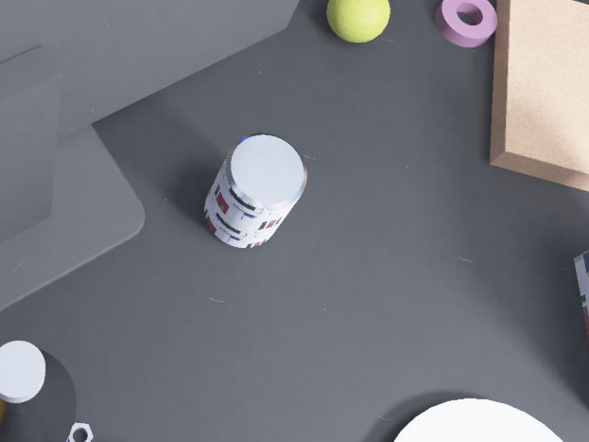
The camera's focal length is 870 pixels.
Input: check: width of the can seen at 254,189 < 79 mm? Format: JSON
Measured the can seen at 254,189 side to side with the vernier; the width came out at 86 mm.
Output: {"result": false}
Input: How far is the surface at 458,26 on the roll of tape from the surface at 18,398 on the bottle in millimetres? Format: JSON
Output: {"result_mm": 878}
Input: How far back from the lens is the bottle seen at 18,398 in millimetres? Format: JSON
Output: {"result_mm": 584}
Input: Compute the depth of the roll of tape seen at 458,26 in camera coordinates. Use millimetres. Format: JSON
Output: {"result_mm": 1238}
